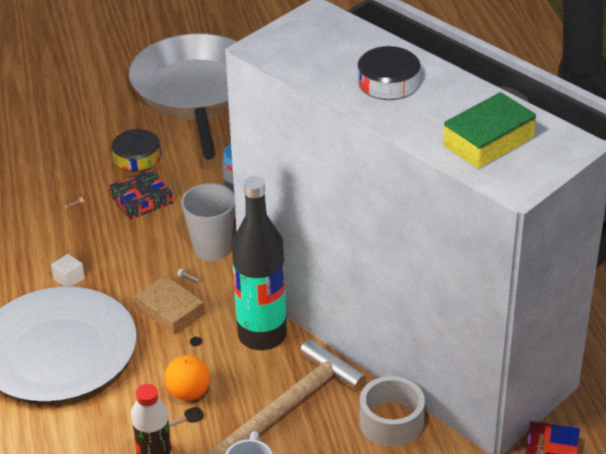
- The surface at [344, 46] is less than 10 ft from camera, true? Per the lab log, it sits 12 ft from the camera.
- no
